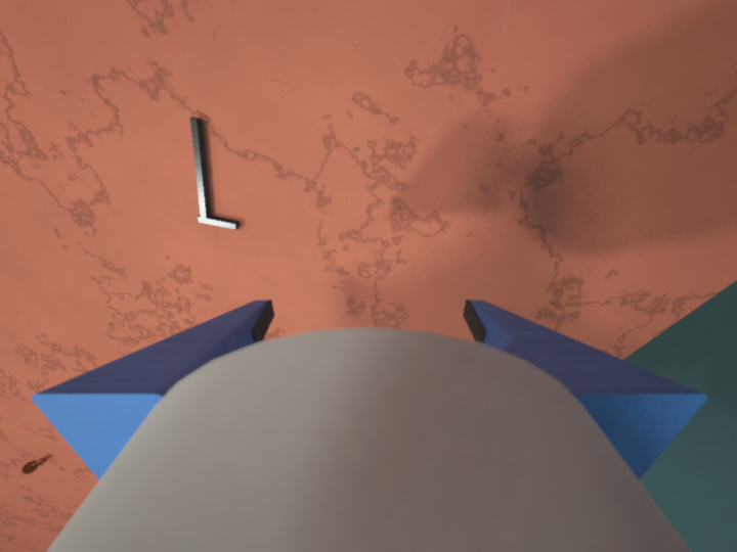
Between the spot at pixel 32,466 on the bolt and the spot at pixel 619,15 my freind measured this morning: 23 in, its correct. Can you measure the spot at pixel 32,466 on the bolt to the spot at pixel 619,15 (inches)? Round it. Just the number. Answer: 23
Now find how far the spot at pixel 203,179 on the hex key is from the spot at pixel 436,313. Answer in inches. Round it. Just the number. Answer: 6
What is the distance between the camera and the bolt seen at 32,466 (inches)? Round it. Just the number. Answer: 12
